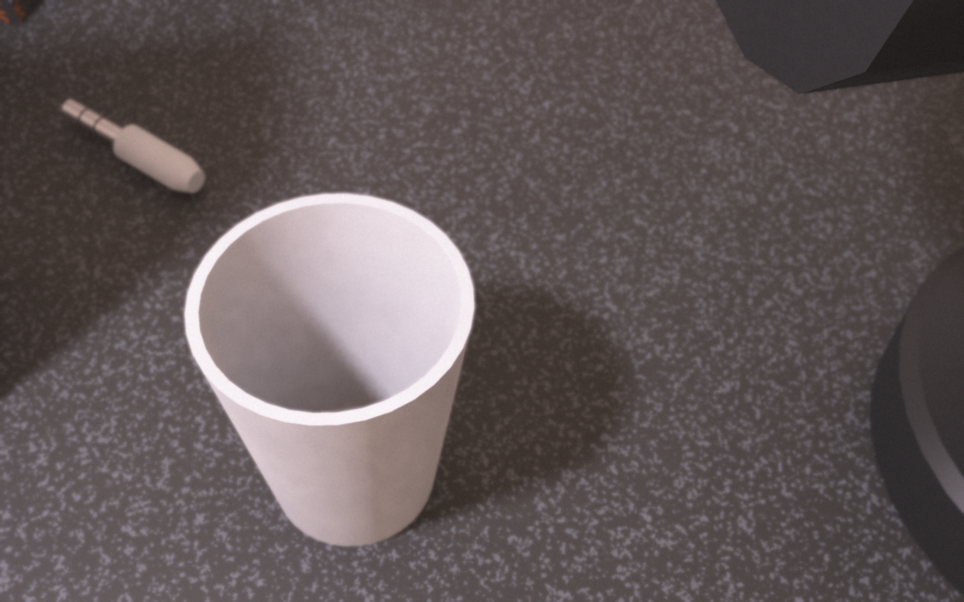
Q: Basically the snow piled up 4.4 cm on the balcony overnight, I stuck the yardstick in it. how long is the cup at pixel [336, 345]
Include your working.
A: Distance from the camera ≈ 28.6 cm
Endpoints: (270, 207), (432, 486)
Size in the image = √((432 − 270)² + (486 − 207)²) = 323 px
Focal length ≈ 1110 px
Actual size = distance from the camera × size in the image / focal length = 28.6 × 323 / 1110 = 8.3 cm
